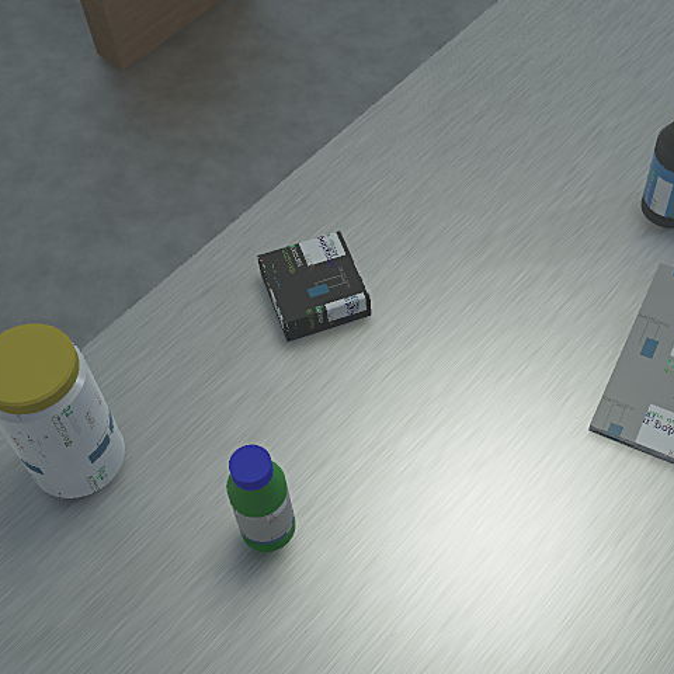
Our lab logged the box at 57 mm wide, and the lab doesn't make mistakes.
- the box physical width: 57 mm
